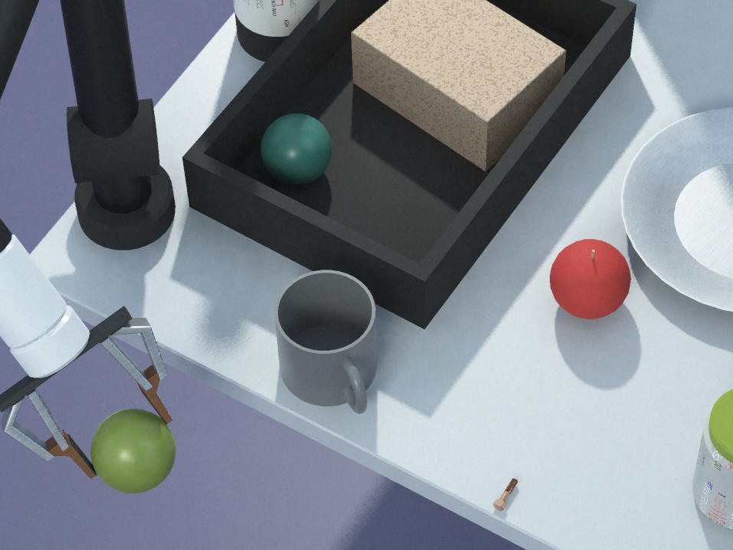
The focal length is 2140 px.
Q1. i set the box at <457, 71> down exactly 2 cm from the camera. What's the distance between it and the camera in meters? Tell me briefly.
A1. 2 cm can't be right. It looks like about 2 meters.

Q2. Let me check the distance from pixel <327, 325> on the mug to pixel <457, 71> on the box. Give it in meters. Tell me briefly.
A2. Close to 0.27 meters.

